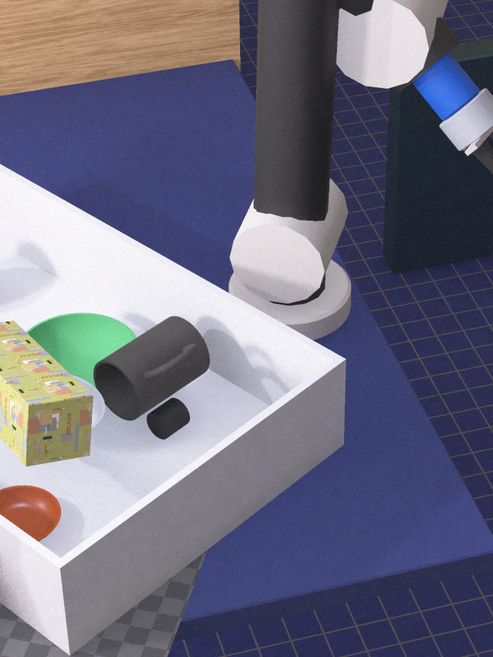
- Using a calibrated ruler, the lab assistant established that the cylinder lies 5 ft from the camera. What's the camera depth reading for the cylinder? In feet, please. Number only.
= 5
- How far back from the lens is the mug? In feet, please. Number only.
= 4.9
